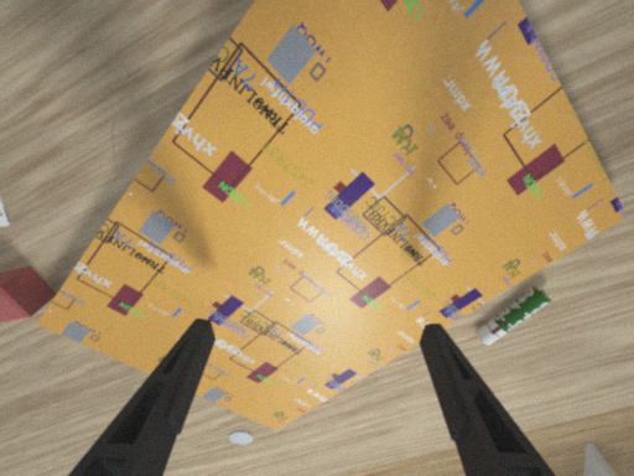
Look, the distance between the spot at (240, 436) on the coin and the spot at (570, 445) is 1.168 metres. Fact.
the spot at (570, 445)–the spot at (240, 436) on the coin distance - 1.168 metres.
